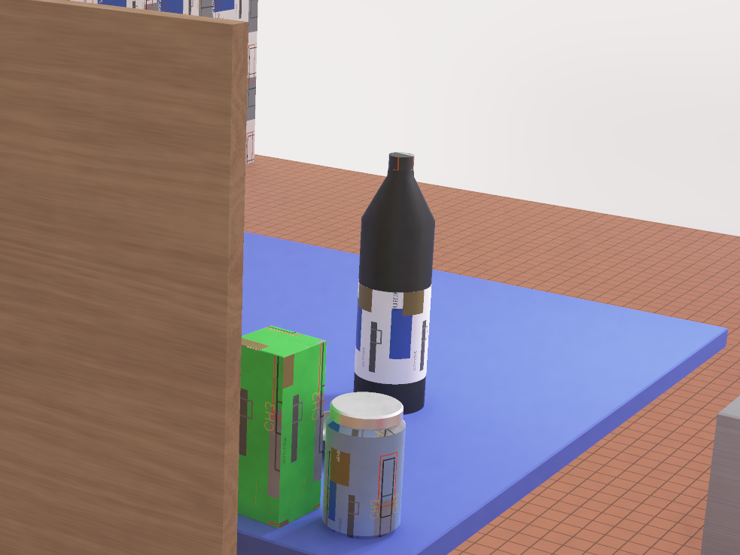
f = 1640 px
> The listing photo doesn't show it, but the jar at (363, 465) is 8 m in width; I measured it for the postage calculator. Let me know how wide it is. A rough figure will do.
About 8cm, going by the photo. Is 8 m a typo?
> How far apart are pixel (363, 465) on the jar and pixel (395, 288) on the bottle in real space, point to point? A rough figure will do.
Approximately 37cm.
